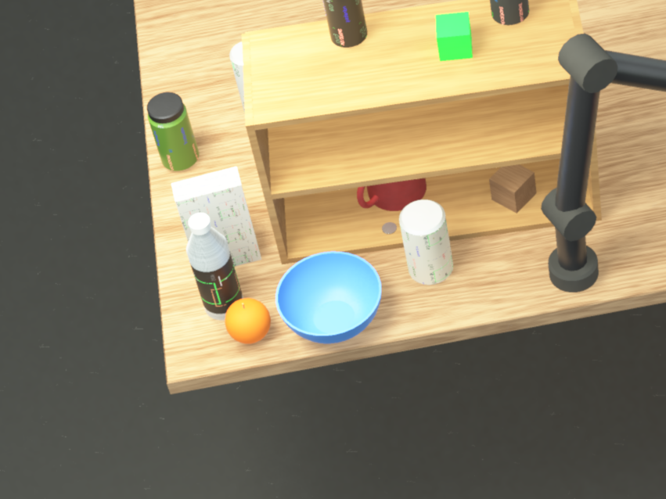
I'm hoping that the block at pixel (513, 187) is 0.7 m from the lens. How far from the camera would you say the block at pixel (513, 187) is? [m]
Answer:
2.96 meters
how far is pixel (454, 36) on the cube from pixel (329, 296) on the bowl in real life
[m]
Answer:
0.44 meters
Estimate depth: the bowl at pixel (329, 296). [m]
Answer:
2.95 meters
